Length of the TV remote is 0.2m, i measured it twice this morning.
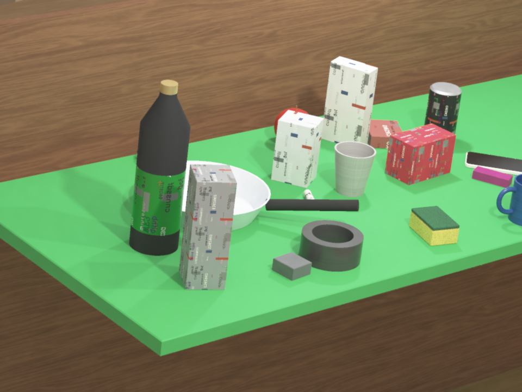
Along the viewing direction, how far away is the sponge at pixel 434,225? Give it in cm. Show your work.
Actual span ≈ 10.3 cm
Opposite edges: (413, 208), (454, 243)
Span in pixels = √((454 - 413)² + (243 - 208)²) = 54 px
Focal length ≈ 2100 px
Distance = focal length × actual span / span in pixels = 2100 × 10.3 / 54 = 400.6 cm
